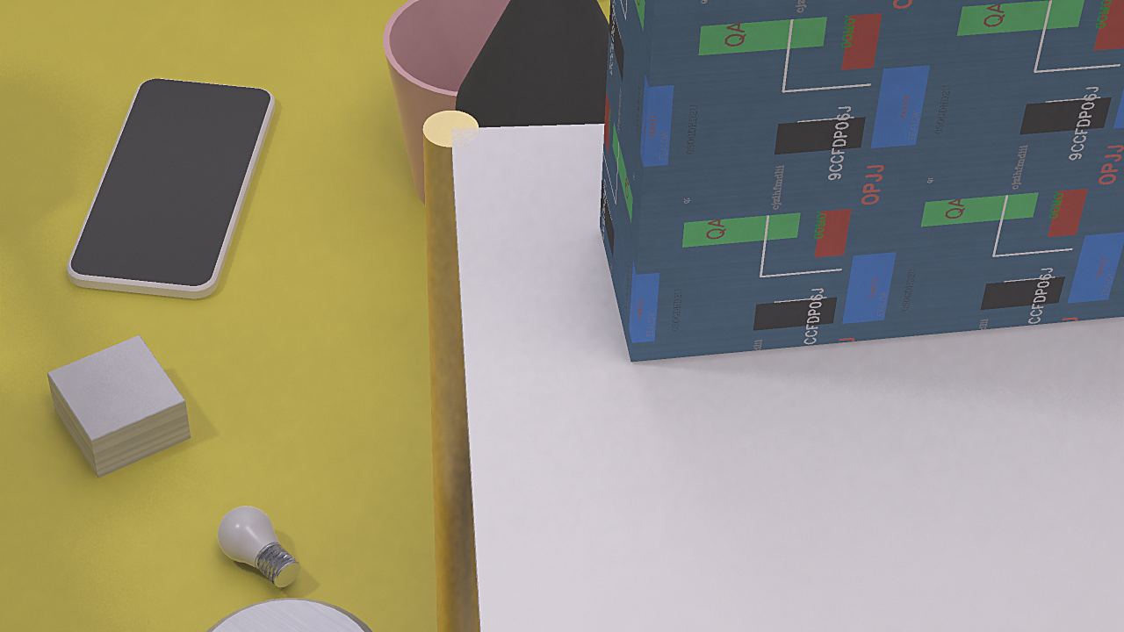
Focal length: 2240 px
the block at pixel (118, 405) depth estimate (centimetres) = 98.4
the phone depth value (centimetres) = 110.7
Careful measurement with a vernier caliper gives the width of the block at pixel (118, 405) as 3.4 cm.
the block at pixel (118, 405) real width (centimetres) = 3.4
